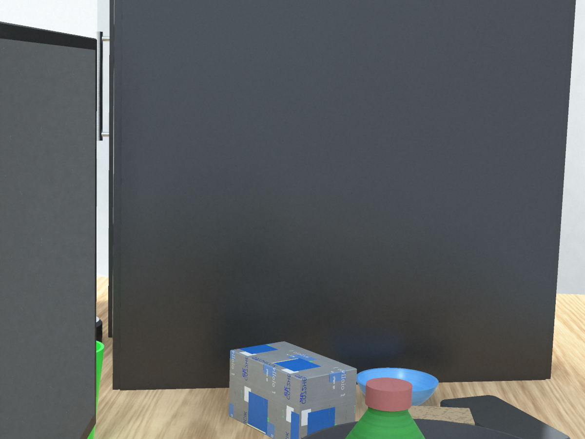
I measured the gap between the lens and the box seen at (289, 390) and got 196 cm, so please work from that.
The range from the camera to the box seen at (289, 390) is 196 cm.
